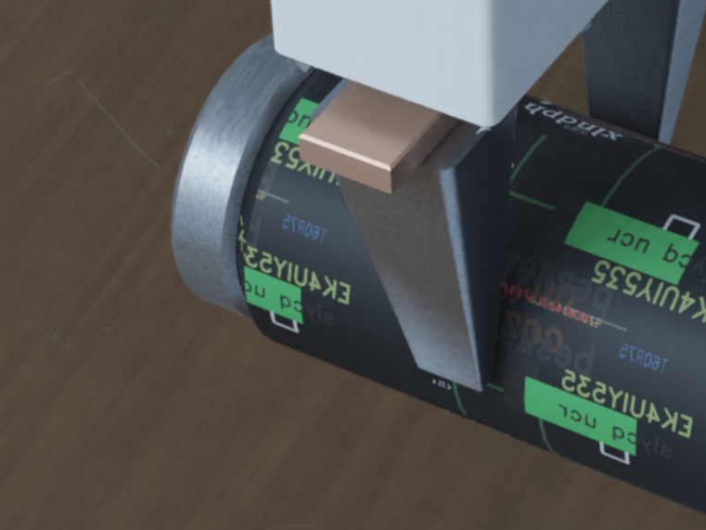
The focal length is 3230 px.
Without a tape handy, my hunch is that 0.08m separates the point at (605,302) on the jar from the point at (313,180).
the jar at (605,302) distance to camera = 0.579m
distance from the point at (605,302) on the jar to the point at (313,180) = 0.063m
